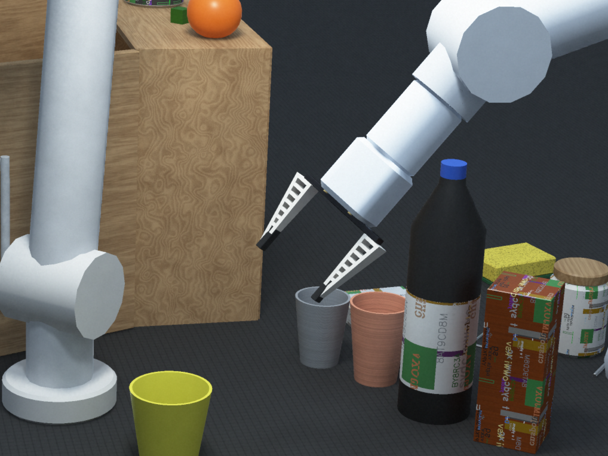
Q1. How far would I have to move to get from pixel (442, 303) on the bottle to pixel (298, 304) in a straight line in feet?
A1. 0.8

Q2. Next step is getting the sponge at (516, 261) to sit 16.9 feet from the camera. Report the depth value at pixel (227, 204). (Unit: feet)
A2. 7.2

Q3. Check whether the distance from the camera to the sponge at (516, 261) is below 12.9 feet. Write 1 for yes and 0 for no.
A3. 1

